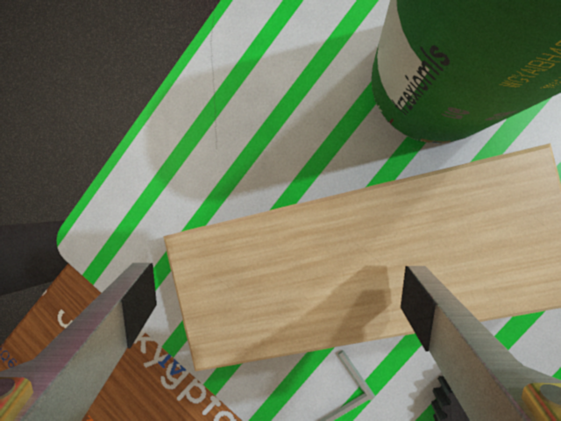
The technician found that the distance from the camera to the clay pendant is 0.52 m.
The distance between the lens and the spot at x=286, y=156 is 0.156 m.
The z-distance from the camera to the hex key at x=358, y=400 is 0.152 m.
